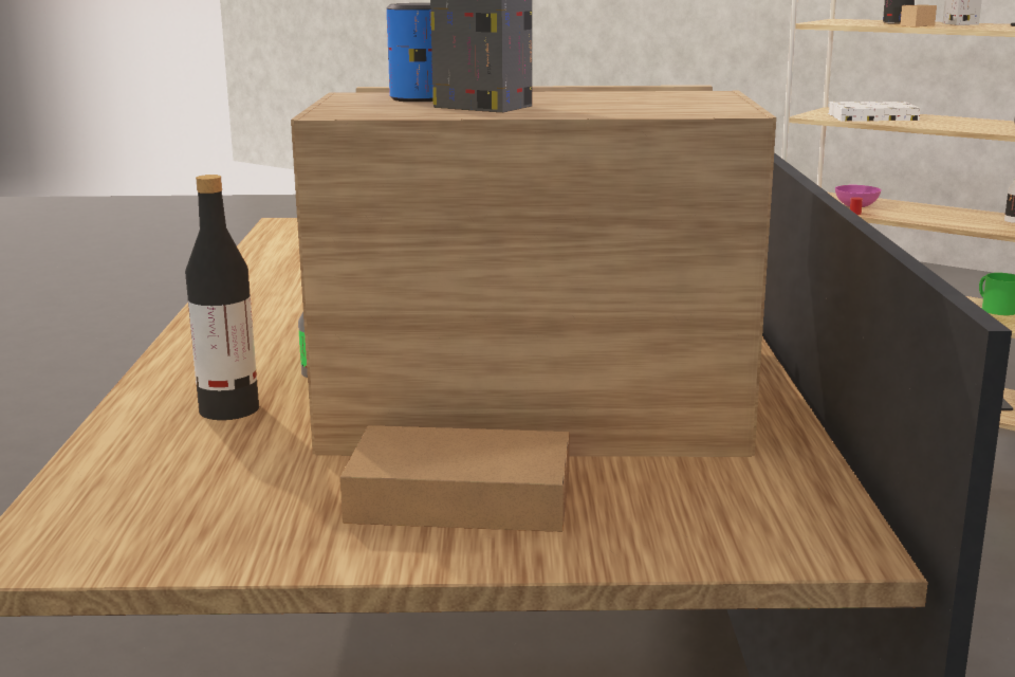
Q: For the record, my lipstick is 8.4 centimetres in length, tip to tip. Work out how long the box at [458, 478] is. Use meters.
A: Along its longest axis, the box at [458, 478] measures 0.229 meters.
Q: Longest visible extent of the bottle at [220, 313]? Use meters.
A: The overall length of the bottle at [220, 313] works out to 0.305 meters.
